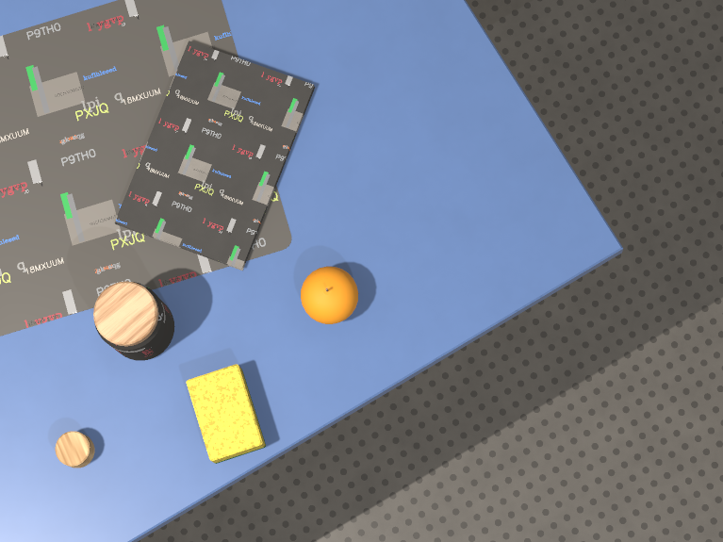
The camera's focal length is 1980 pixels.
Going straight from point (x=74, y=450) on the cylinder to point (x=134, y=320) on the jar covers 0.6 ft.
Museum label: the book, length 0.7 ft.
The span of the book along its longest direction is 0.7 ft.
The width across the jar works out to 0.2 ft.
